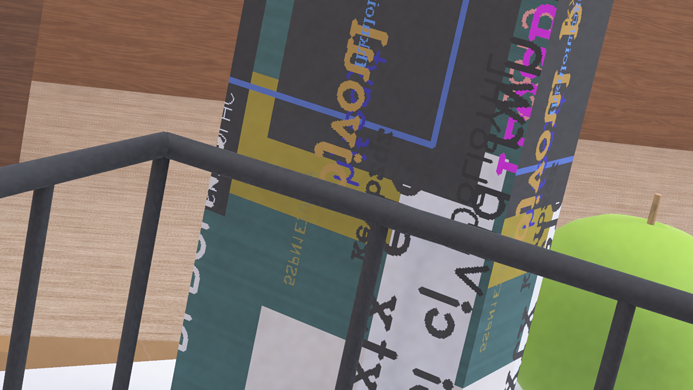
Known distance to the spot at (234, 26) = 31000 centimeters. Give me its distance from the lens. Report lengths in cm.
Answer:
31000 centimeters can't be right. It looks like about 406.1 centimeters.
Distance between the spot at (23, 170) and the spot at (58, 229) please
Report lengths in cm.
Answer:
~239.1 centimeters
